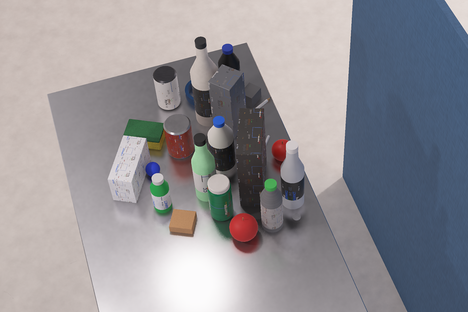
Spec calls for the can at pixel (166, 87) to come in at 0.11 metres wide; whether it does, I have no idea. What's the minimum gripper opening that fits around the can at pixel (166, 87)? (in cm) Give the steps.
Depth ≈ 254.8 cm
Edge pixels: (155, 90), (178, 85)
Size in the image = √((178 − 155)² + (90 − 85)²) = 24 px
Focal length ≈ 910 px
Actual size = depth × size in the image ÷ focal length = 254.8 × 24 ÷ 910 = 6.7 cm
